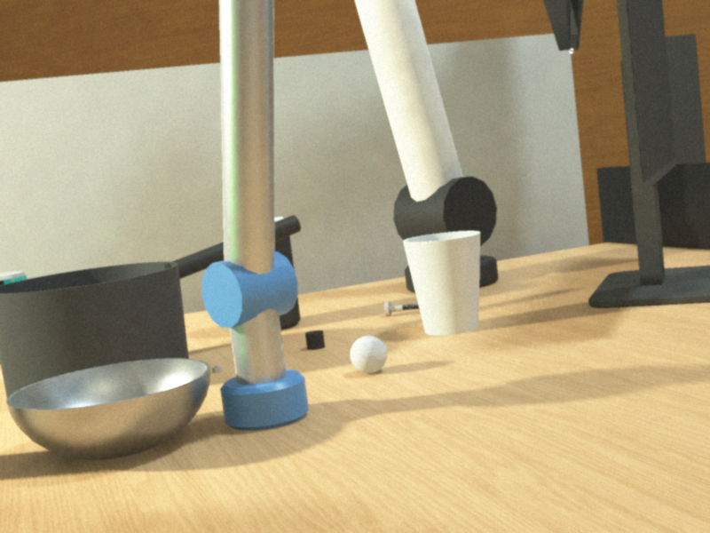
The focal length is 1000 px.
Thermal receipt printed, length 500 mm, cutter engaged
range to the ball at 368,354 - 947 mm.
